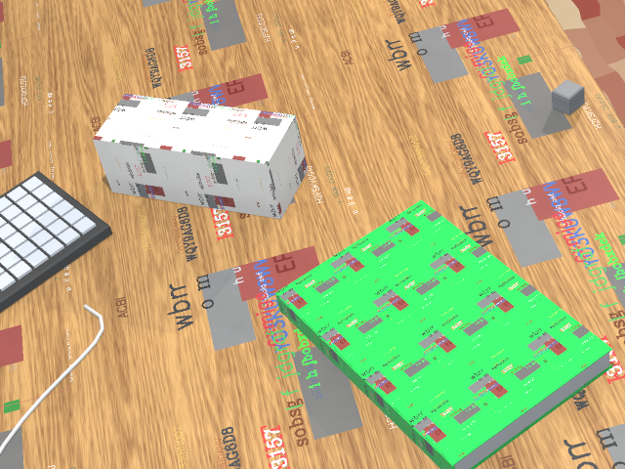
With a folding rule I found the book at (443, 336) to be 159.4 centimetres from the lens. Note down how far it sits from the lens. 159.4 centimetres
